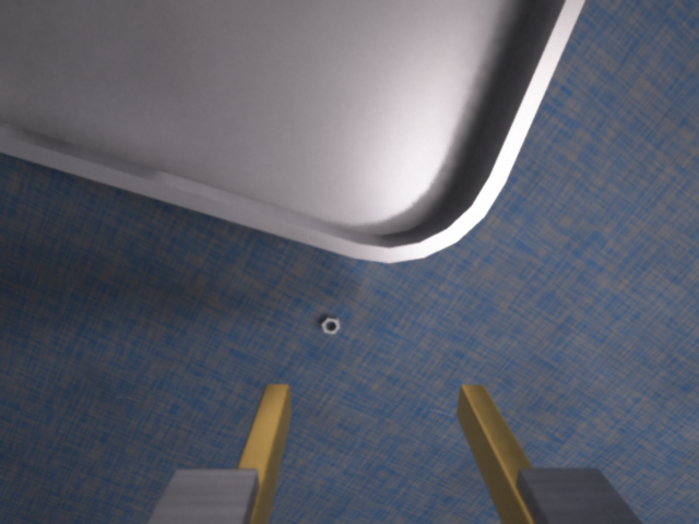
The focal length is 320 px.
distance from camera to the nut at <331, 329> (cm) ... 19.1
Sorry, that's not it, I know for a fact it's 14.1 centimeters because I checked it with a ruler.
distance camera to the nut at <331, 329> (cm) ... 14.1
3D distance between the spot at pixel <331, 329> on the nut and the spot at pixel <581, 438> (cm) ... 14.4
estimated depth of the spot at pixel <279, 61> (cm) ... 11
